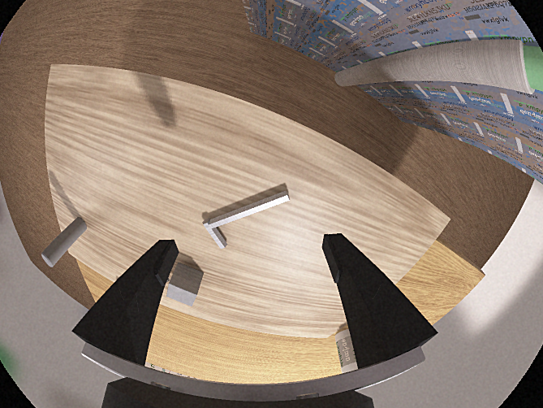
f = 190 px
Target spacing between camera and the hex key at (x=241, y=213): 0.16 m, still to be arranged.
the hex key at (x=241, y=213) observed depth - 0.15 m
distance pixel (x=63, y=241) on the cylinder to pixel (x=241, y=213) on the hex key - 0.22 m
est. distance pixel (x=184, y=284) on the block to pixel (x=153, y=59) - 1.15 m
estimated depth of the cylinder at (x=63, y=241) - 0.13 m
